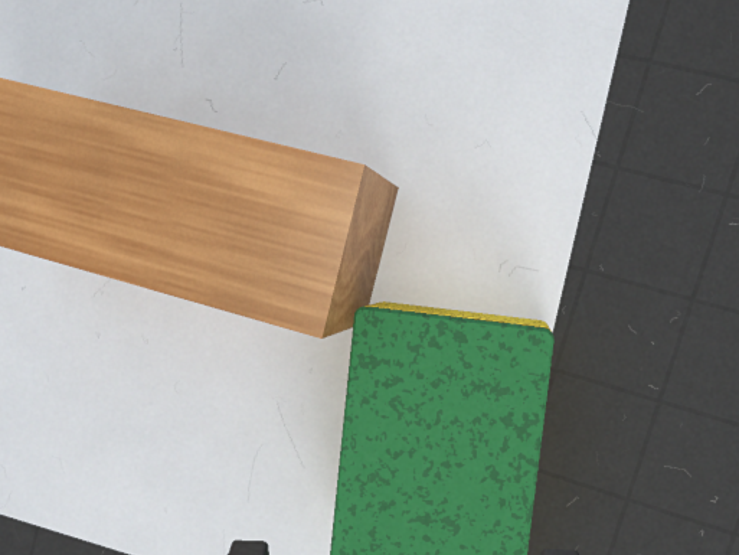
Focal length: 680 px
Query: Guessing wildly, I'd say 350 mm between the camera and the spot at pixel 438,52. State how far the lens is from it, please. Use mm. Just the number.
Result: 269
